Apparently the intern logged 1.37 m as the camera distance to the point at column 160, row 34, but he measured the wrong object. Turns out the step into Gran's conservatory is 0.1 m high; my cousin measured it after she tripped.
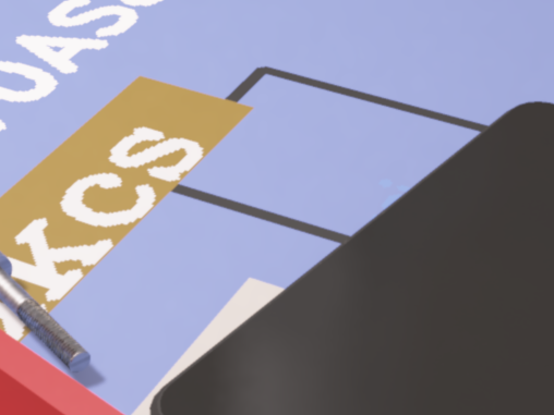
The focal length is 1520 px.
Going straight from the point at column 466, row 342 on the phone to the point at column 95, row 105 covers 0.13 m.
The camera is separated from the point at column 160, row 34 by 0.41 m.
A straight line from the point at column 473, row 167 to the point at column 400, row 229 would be 0.03 m long.
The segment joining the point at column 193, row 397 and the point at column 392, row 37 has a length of 0.16 m.
